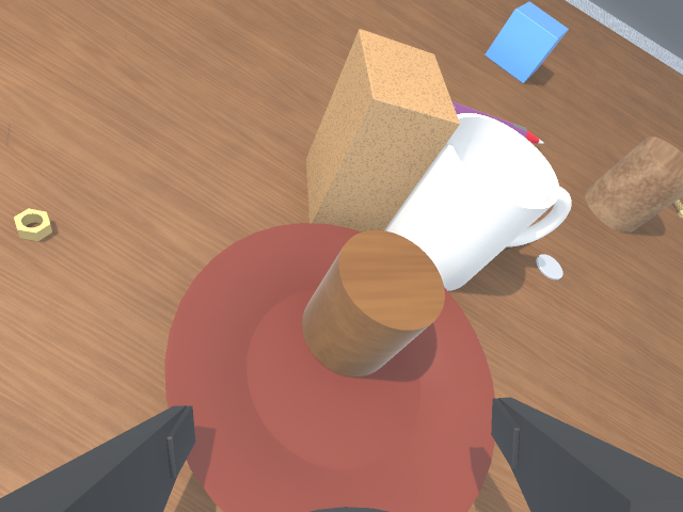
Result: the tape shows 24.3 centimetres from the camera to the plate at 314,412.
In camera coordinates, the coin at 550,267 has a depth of 40.2 centimetres.
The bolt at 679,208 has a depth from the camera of 57.1 centimetres.
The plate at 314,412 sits 24.3 centimetres from the camera.
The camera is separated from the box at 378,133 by 25.9 centimetres.
